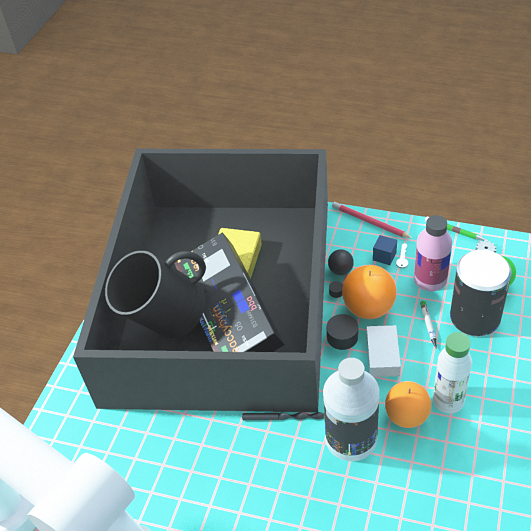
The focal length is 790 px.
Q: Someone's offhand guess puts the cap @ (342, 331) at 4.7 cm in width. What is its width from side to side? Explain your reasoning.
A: Distance from the camera ≈ 111.3 cm
Opposite edges: (326, 331), (357, 331)
Size in pixels = 357 − 326 = 31 px
Physical size = distance from the camera × size in pixels / focal length = 111.3 × 31 / 790 = 4.4 cm
